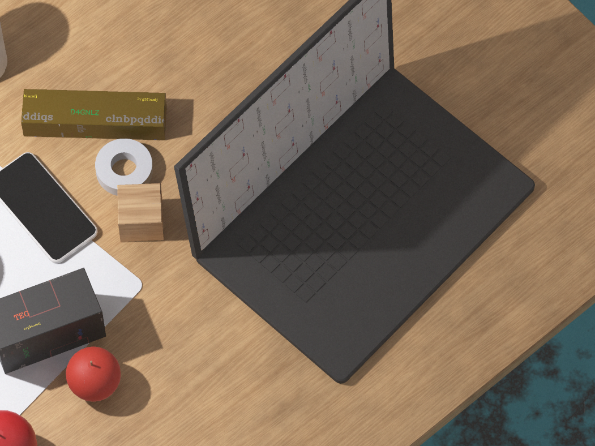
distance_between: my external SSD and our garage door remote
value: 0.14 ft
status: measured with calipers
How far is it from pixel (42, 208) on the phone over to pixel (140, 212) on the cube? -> 0.4 ft.
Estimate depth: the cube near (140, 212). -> 9.7 ft.
